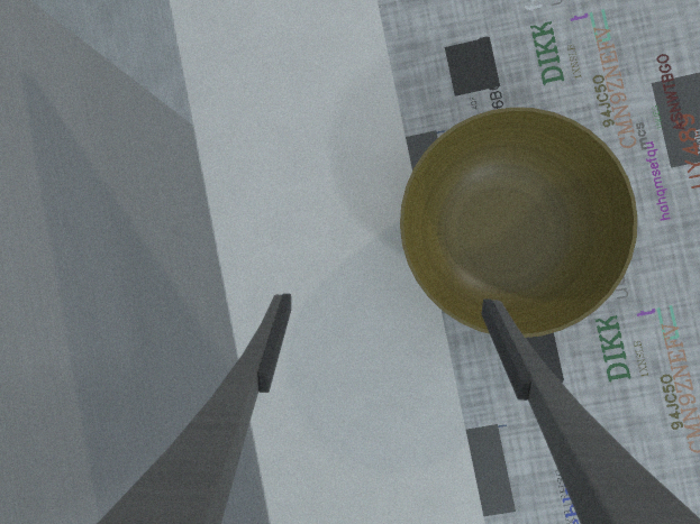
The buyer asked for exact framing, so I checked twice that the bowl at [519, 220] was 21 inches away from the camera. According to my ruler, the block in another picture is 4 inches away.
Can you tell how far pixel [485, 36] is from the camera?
Pixel [485, 36] is at a depth of 22 inches.
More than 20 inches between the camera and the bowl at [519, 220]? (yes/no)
yes
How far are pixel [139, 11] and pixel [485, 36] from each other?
Going straight from pixel [139, 11] to pixel [485, 36] covers 53 inches.
